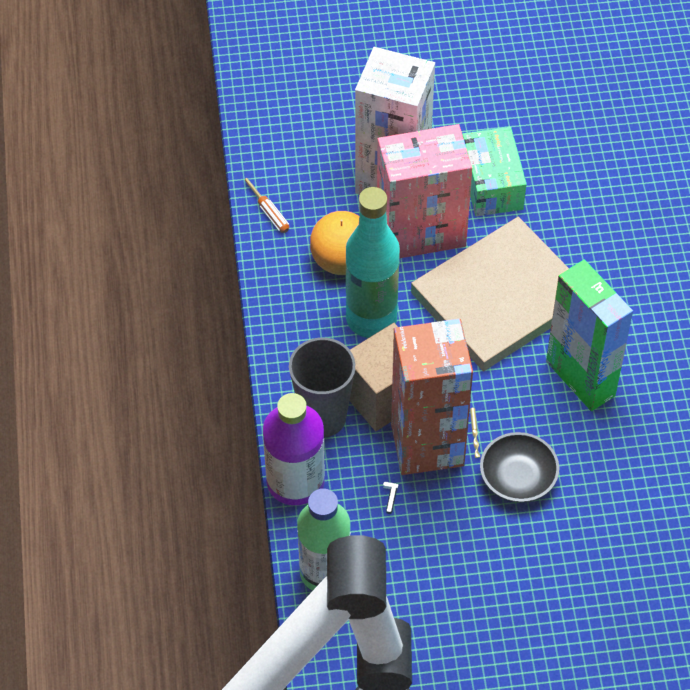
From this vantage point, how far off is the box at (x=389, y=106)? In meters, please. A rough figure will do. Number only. 2.3
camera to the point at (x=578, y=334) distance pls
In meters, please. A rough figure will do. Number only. 2.2
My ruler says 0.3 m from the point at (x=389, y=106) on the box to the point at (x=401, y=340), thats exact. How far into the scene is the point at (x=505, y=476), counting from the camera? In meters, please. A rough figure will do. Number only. 2.1
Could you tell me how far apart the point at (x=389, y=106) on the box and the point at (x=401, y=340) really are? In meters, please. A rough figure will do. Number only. 0.3
